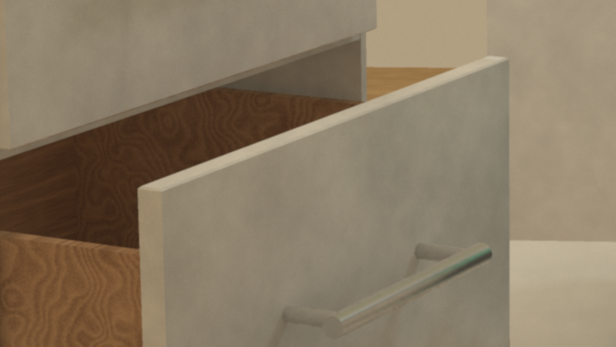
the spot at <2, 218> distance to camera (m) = 1.58
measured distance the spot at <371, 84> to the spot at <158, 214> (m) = 4.65
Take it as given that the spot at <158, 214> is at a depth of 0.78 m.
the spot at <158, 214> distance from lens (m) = 0.78
